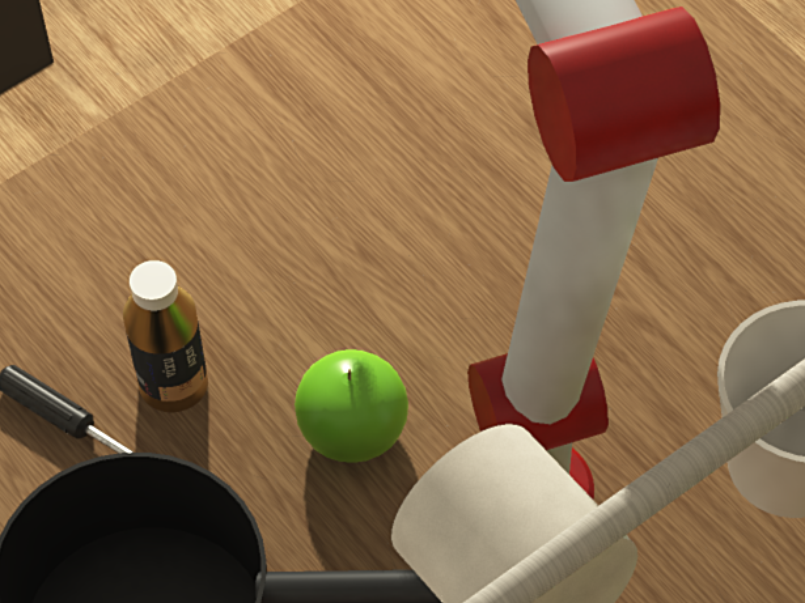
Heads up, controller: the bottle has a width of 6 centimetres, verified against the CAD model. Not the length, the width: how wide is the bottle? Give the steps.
True size = 6.0 cm (given)
So the width is 6.0 cm.
